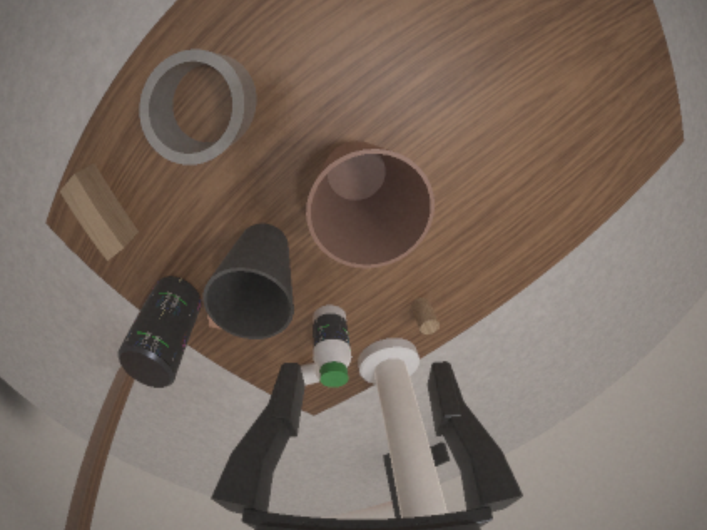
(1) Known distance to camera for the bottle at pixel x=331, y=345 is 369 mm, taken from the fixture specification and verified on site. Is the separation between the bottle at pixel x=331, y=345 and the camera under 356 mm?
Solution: Nope
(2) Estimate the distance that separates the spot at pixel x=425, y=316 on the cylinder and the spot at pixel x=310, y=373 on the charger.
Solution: It comes to 207 mm.
